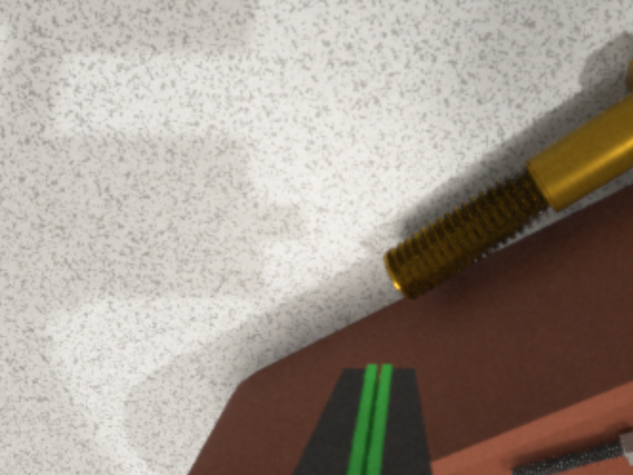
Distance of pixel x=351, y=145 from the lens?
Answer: 168 mm
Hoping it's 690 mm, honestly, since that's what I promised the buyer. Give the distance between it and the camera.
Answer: 168 mm
